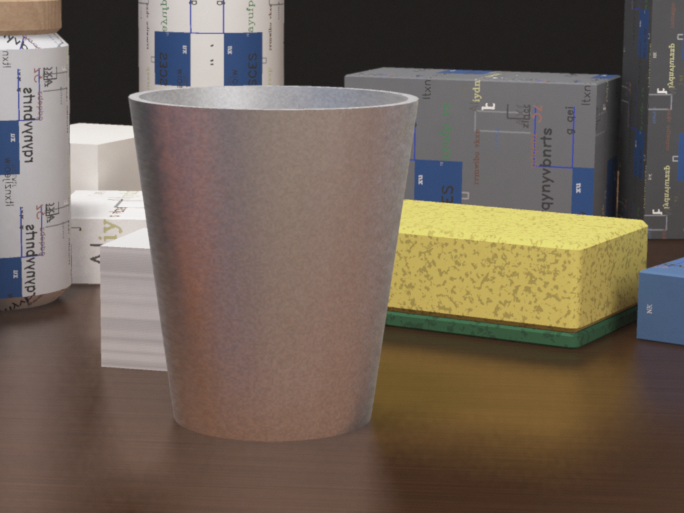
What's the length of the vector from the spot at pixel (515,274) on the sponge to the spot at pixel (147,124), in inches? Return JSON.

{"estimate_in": 7.5}

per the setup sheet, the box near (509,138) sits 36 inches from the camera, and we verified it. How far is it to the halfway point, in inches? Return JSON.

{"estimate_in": 18}

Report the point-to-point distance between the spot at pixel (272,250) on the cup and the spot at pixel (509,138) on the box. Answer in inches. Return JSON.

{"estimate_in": 16}

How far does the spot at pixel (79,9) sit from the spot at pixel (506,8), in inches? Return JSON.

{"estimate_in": 47.8}

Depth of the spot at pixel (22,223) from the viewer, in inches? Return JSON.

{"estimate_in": 28.3}

